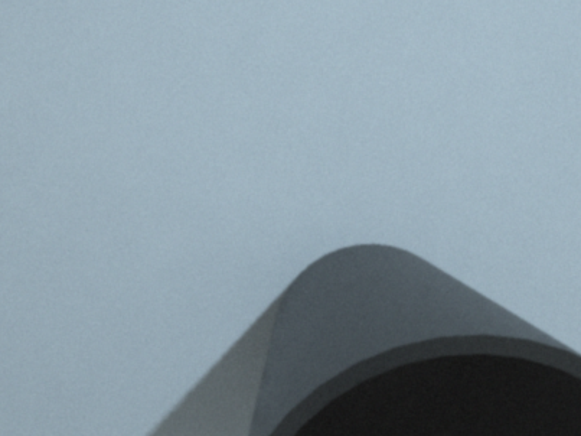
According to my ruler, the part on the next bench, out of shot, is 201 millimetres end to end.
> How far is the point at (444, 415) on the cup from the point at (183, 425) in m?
0.072
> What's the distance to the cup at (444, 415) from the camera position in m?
0.211
